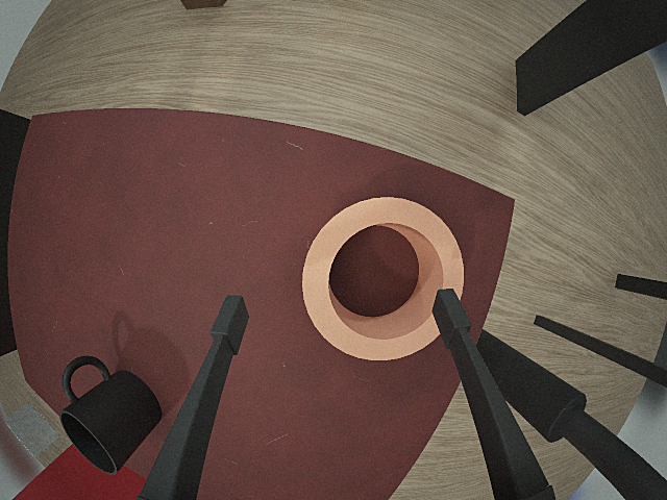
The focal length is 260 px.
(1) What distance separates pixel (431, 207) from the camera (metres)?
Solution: 0.206 m
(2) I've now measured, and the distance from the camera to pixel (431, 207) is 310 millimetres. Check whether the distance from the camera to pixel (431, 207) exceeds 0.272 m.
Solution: Yes
